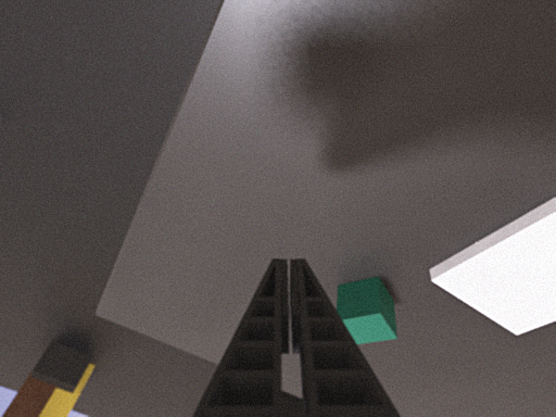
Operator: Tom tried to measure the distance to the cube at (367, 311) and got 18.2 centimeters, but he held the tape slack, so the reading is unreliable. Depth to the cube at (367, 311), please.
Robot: It's 24.5 centimeters away.
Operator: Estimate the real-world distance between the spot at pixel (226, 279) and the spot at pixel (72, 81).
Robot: About 126.8 centimeters, straight-line.
